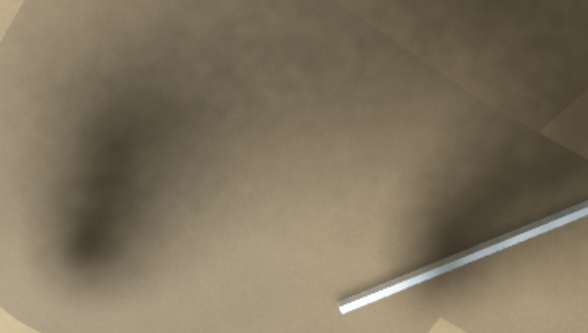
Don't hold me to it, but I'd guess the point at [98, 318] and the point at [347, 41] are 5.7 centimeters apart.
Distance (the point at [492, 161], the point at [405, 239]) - 2.3 centimeters
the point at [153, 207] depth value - 16.7 centimeters
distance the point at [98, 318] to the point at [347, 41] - 7.9 centimeters
